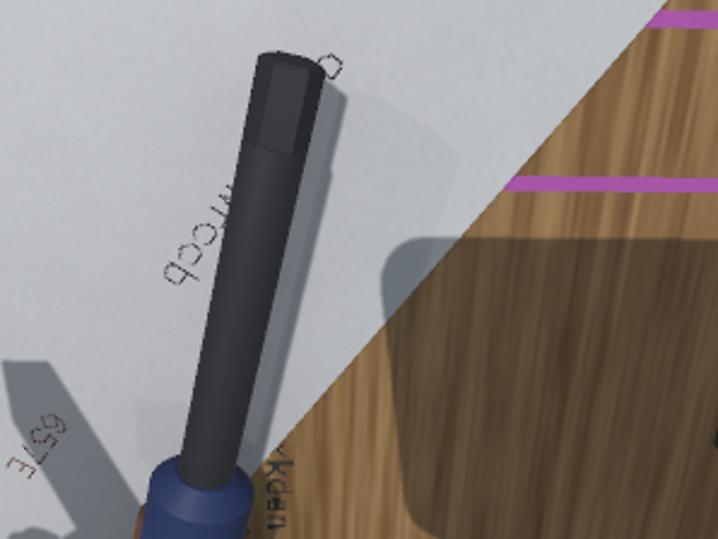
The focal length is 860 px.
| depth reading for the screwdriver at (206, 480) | 11.8 centimeters |
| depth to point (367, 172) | 11.3 centimeters |
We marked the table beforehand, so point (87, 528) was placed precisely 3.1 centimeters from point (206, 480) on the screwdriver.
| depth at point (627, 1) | 10.4 centimeters |
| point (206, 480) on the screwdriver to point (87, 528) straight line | 3.1 centimeters |
